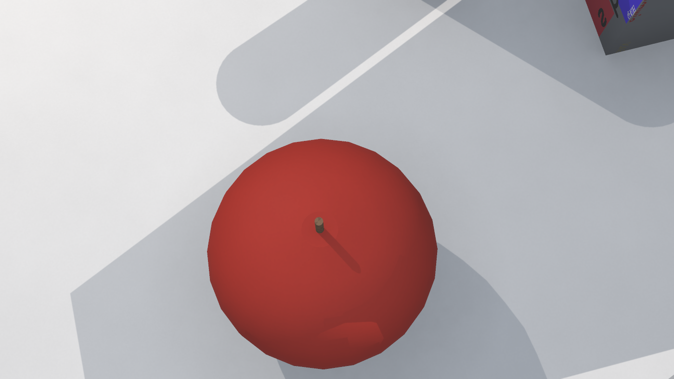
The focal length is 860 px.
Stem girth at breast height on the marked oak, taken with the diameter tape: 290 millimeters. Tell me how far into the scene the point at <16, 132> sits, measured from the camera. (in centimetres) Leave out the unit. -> 34.3
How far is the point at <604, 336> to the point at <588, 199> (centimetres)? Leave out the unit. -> 5.3
